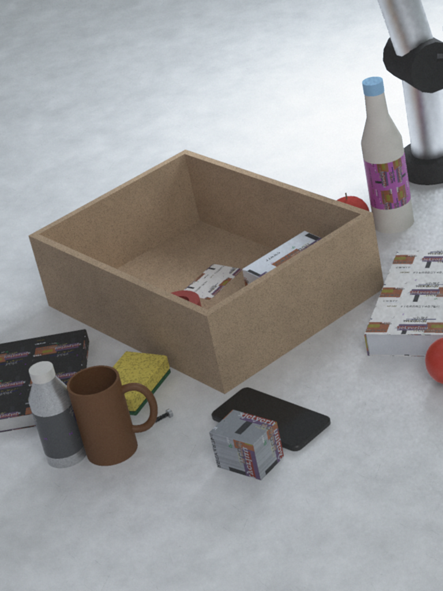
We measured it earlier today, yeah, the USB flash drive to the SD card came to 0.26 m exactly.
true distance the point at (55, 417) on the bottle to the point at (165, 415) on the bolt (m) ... 0.15
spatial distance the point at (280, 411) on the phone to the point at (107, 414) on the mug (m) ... 0.22
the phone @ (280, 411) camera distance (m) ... 1.92
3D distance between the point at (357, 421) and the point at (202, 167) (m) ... 0.59
